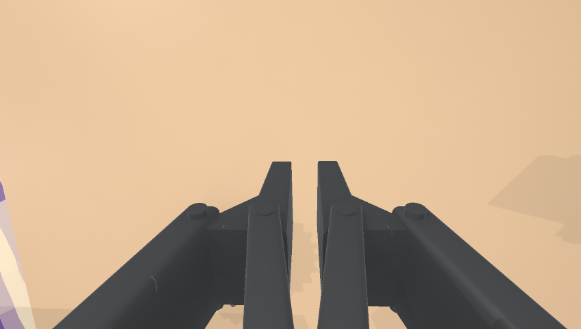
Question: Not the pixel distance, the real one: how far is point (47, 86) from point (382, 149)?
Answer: Roughly 6.5 inches.

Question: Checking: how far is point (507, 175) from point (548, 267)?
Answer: Roughly 1.8 inches.

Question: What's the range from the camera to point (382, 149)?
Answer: Roughly 6.1 inches.

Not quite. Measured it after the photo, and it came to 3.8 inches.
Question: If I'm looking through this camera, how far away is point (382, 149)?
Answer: 3.8 inches.

